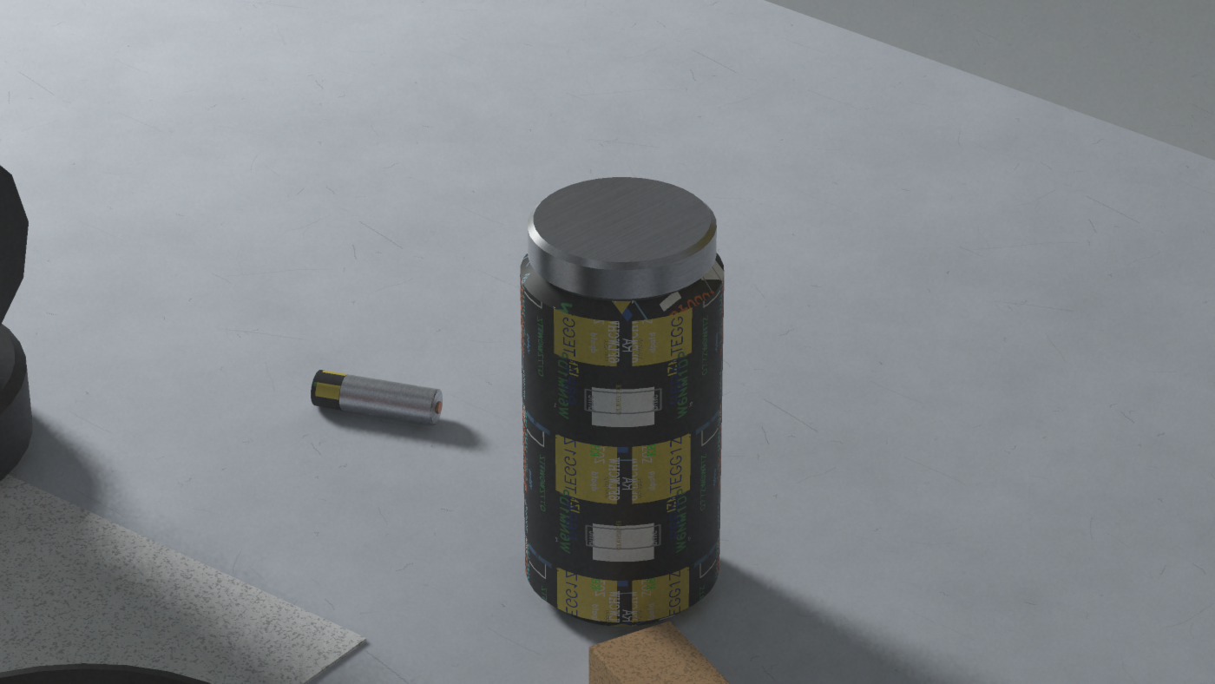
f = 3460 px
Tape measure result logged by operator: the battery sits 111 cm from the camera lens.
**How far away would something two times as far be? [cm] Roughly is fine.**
222 cm

